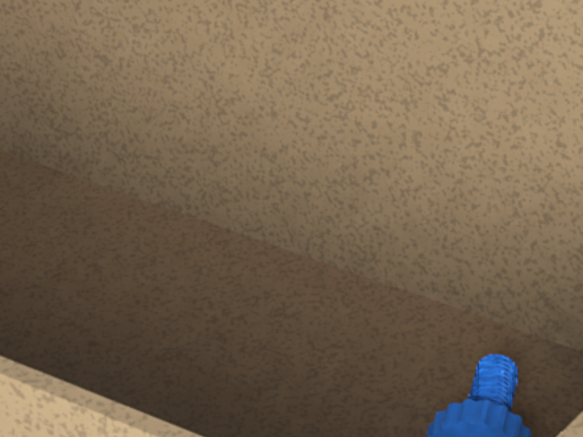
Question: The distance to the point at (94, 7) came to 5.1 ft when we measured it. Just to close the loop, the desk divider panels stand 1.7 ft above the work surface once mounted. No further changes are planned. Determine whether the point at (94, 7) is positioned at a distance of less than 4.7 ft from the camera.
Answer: no

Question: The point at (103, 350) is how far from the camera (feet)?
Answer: 4.8

